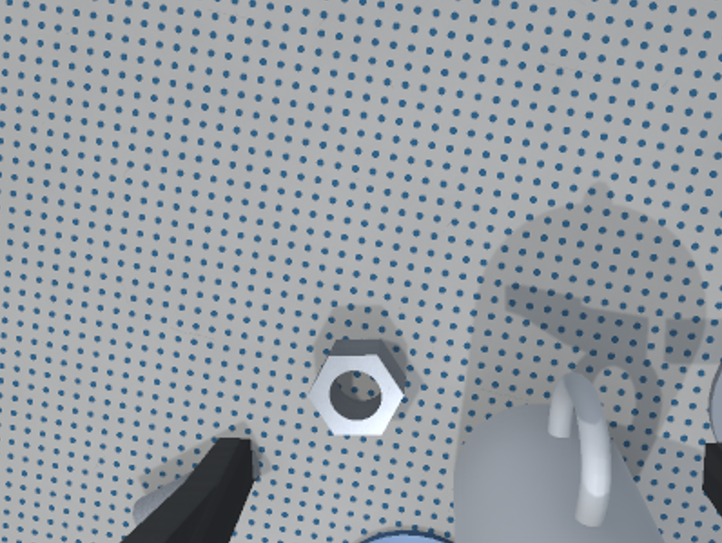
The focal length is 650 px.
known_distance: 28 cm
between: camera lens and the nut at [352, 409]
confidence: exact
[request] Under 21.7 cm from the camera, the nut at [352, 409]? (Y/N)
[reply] N
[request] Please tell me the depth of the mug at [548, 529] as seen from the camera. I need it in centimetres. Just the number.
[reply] 20.4
